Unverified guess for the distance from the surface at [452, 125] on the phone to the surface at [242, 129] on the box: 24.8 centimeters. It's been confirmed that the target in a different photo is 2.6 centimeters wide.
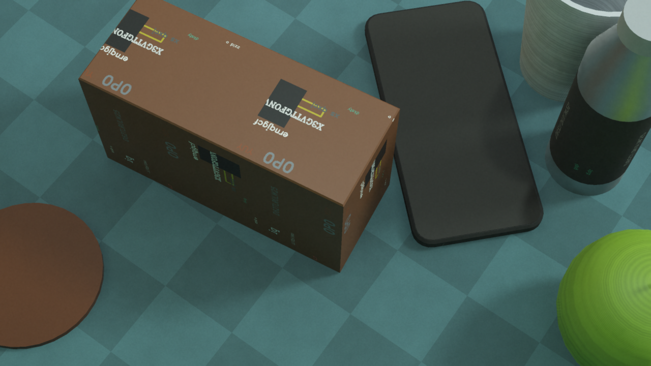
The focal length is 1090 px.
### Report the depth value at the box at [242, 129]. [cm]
55.7 centimeters

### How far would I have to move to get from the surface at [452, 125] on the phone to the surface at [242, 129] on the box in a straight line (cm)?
15.3 centimeters

